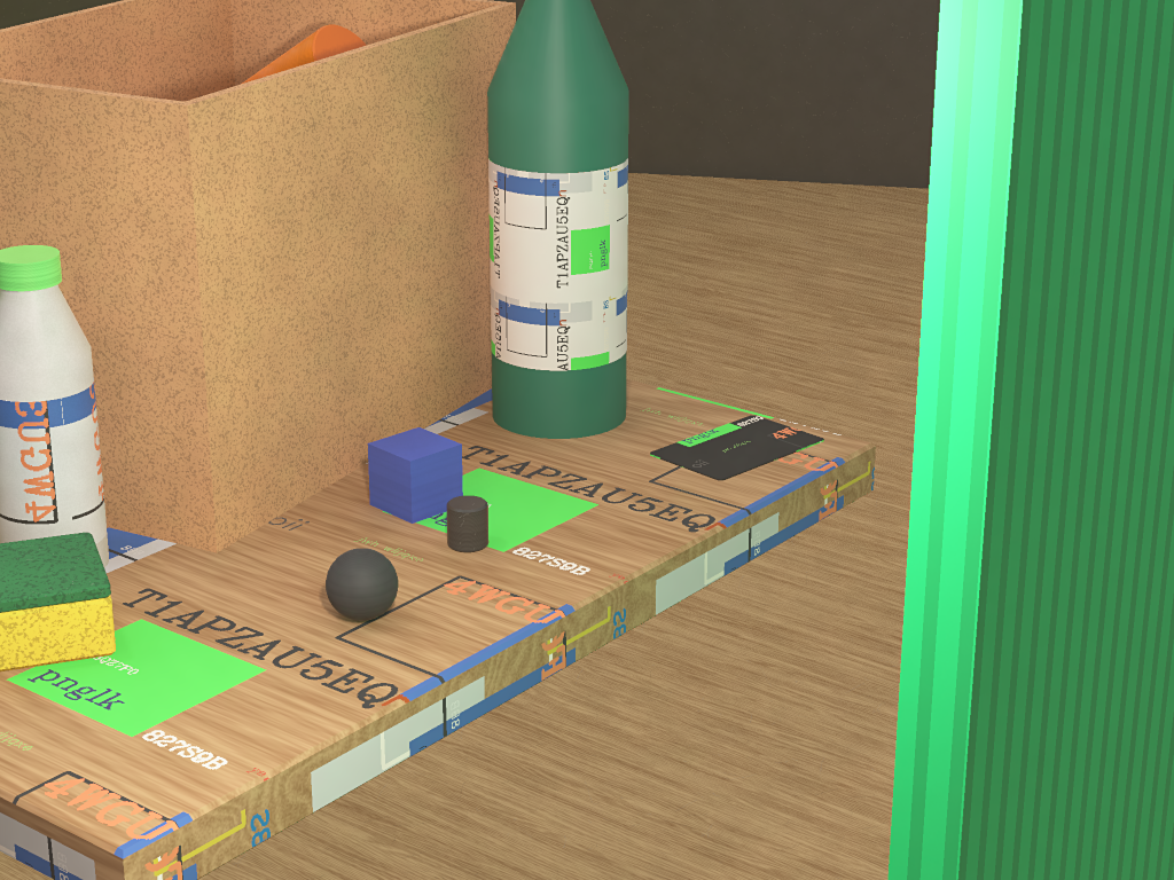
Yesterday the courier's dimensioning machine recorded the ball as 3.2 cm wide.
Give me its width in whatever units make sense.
3.2 cm.
